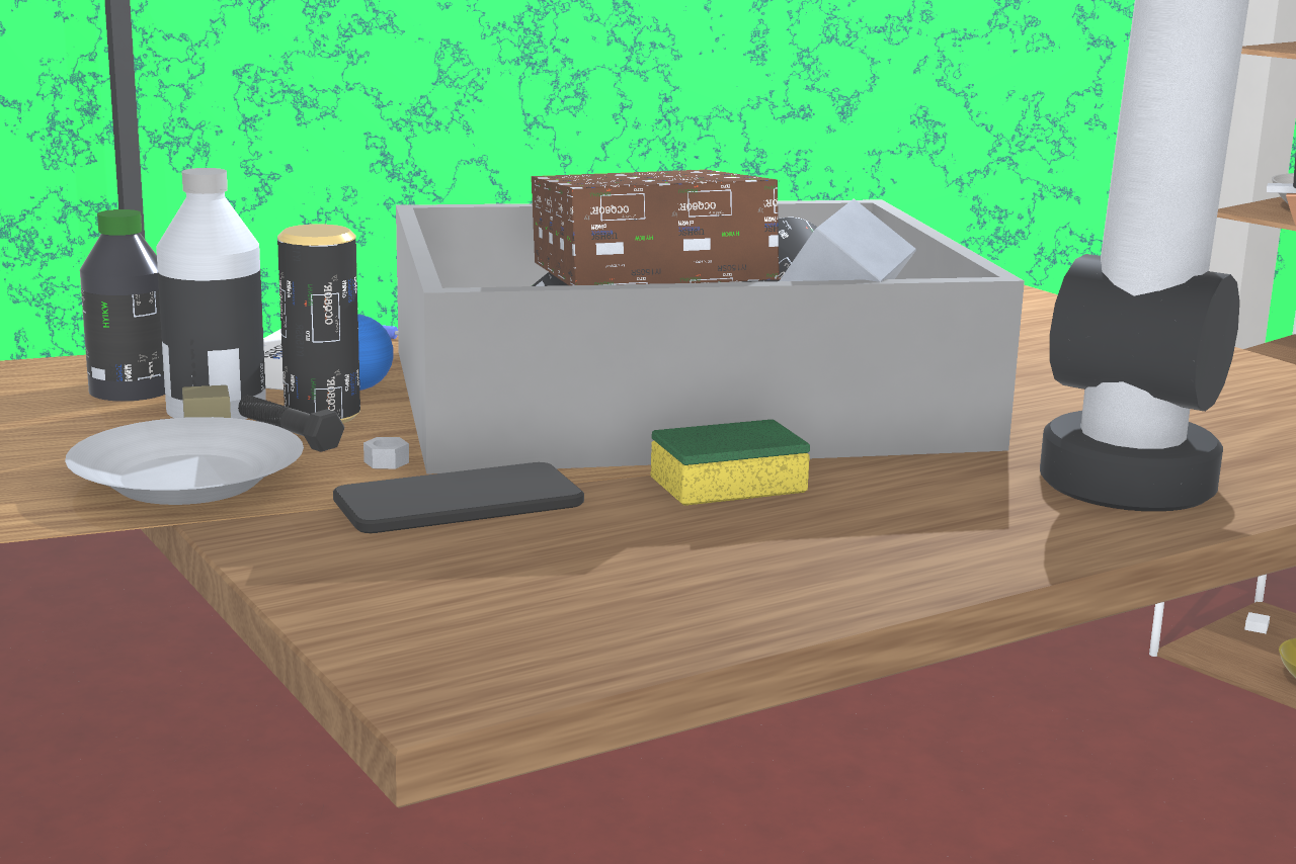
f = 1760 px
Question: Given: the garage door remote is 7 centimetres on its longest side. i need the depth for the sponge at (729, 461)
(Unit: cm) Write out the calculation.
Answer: Actual size ≈ 10.0 cm
Endpoints: (651, 469), (808, 454)
Apparent size = √((808 − 651)² + (469 − 454)²) = 158 px
Distance from the camera = focal length × actual size / apparent size = 1760 × 10.0 / 158 = 111.4 cm
